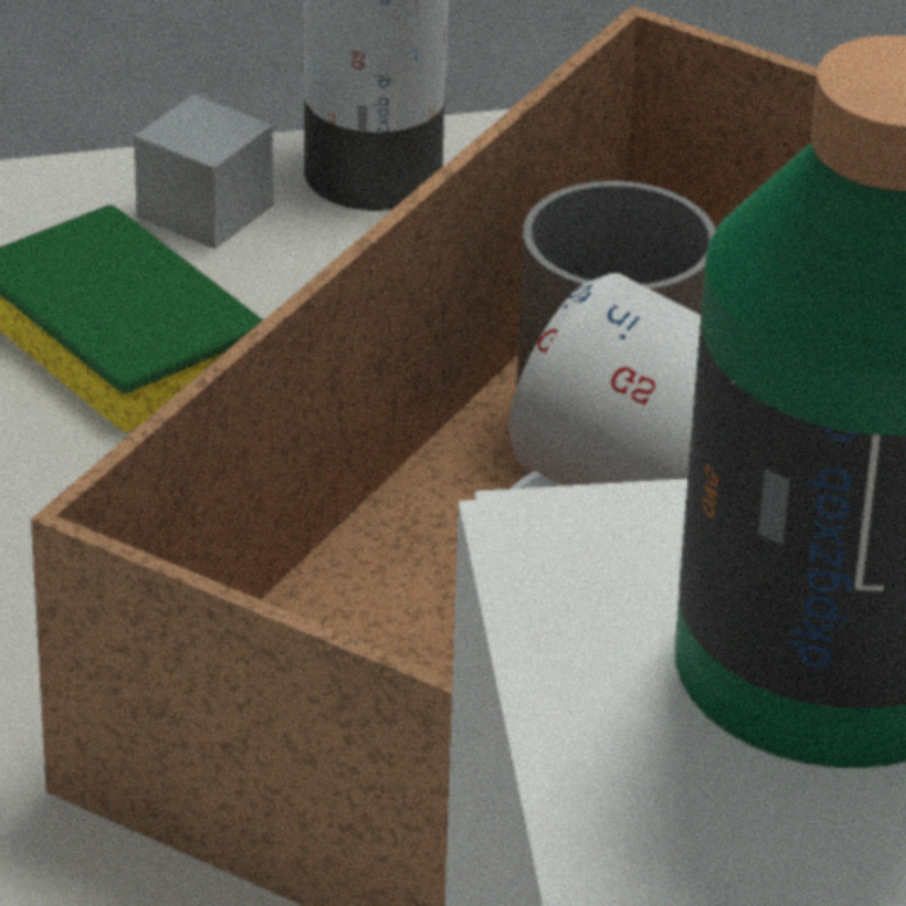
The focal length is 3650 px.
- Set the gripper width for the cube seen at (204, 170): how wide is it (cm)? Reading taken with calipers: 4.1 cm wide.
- 4.1 cm
